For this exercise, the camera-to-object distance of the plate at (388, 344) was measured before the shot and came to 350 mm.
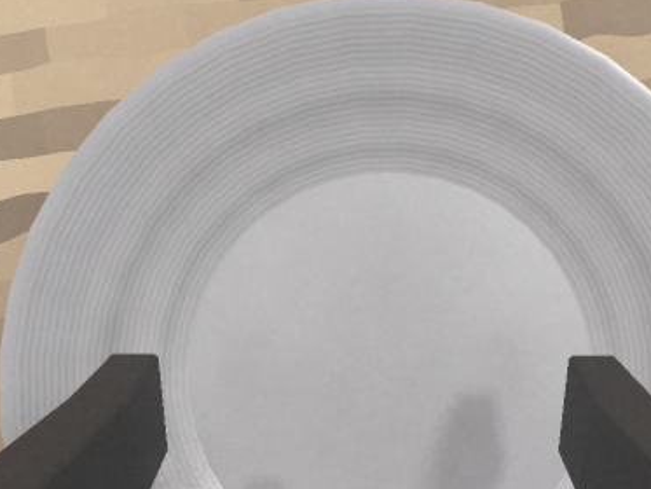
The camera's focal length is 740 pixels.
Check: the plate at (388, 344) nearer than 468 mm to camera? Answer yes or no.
yes

